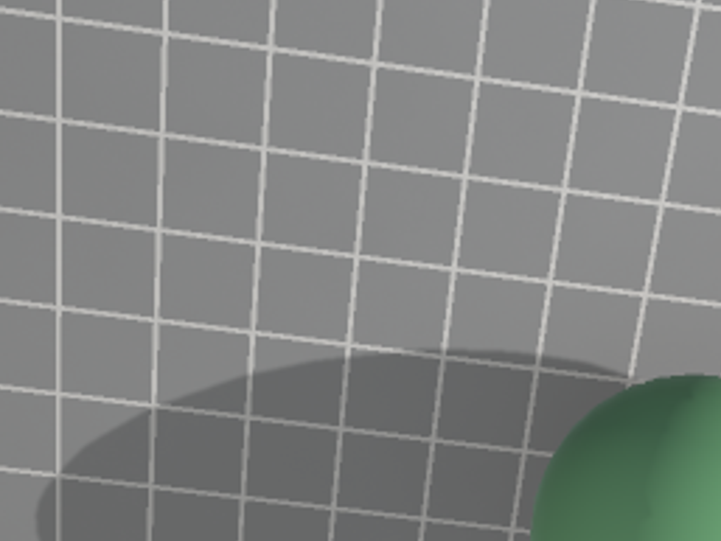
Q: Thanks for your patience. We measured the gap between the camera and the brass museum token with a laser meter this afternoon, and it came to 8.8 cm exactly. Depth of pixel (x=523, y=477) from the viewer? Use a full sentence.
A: The distance between the lens and pixel (x=523, y=477) is 23.2 cm.
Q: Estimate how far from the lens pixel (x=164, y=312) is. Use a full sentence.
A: The camera depth at pixel (x=164, y=312) is 23 cm.
